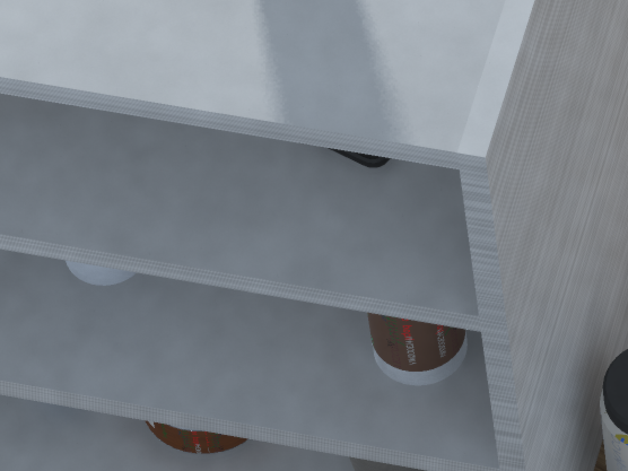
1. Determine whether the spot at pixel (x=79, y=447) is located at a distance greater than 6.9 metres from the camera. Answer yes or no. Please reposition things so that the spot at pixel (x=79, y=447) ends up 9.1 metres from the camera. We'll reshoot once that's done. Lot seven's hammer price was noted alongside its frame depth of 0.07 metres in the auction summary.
No
